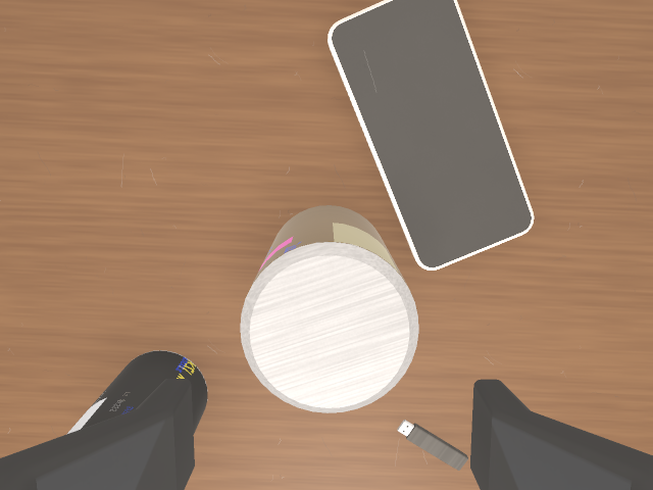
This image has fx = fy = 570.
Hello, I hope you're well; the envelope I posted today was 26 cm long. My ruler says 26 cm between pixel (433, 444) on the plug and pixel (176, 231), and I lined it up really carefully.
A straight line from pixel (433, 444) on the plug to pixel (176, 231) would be 26 cm long.
